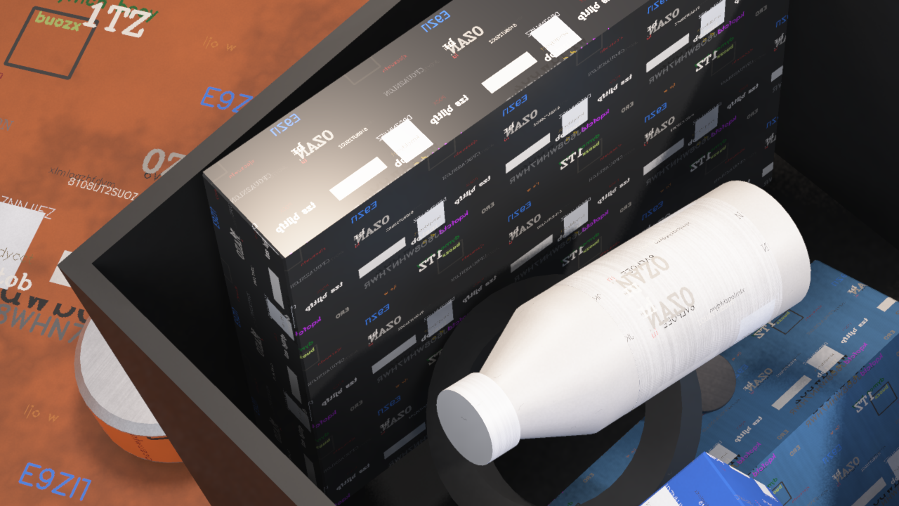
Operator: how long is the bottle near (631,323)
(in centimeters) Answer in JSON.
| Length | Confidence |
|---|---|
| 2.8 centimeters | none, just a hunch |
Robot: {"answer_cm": 15.3}
